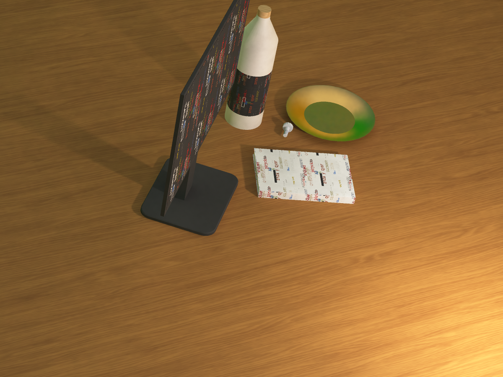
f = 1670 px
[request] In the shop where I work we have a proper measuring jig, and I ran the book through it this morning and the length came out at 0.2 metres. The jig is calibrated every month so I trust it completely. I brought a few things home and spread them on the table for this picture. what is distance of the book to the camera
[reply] 3.37 metres
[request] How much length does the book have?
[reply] 0.2 metres
